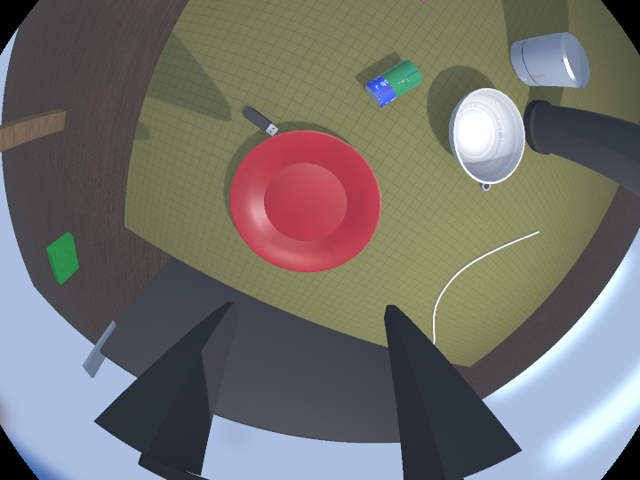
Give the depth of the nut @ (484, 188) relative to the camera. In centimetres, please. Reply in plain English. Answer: The distance from the camera to the nut @ (484, 188) is 27.8 centimeters.
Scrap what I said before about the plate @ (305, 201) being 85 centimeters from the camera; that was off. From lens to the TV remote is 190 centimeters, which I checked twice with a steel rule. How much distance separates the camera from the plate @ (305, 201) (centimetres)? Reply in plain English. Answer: The plate @ (305, 201) sits 30.2 centimeters from the camera.
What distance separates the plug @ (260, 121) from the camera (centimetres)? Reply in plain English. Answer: The range from the camera to the plug @ (260, 121) is 24.6 centimeters.
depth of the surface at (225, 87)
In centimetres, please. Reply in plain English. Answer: The depth of the surface at (225, 87) is 23 centimeters.
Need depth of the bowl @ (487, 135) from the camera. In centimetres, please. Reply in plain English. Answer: The camera depth at the bowl @ (487, 135) is 23.9 centimeters.
